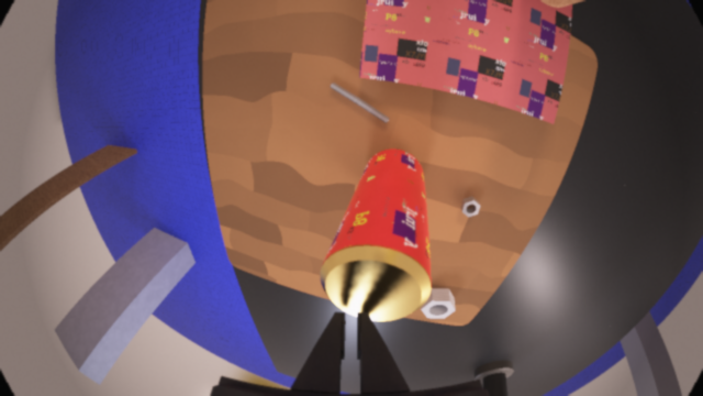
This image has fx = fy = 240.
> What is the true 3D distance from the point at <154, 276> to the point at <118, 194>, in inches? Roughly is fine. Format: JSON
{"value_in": 48}
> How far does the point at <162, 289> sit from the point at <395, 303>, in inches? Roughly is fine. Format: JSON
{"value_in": 78}
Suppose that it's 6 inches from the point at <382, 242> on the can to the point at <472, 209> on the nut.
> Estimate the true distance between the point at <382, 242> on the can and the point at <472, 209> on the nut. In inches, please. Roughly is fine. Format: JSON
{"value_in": 6}
